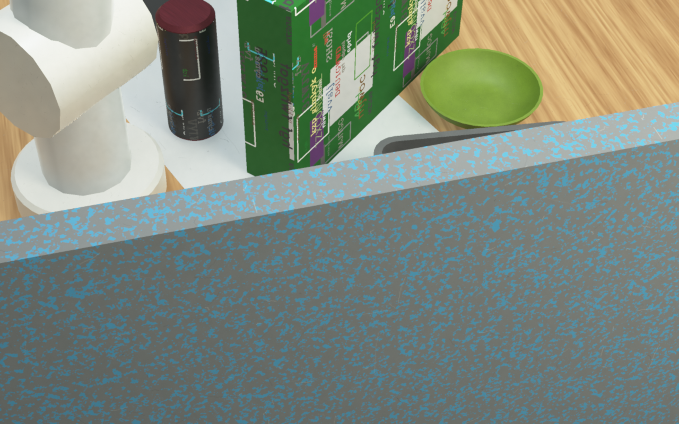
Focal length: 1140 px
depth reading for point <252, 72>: 962 millimeters
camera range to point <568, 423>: 565 millimeters
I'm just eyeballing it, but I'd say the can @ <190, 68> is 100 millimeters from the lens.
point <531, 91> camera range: 1117 millimeters
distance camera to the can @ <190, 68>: 1019 millimeters
